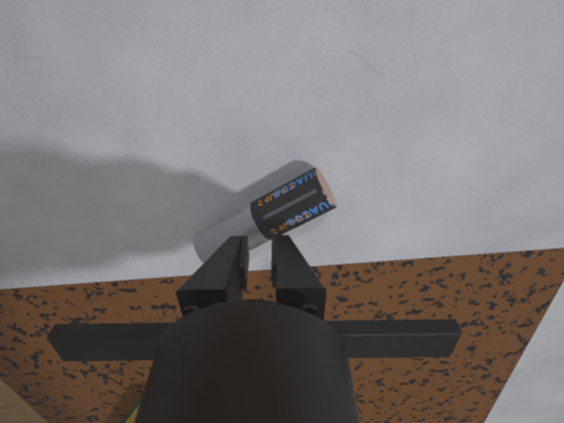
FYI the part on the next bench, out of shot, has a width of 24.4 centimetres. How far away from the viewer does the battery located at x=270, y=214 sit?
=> ~15.4 centimetres
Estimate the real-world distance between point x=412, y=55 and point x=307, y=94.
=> ~4.3 centimetres
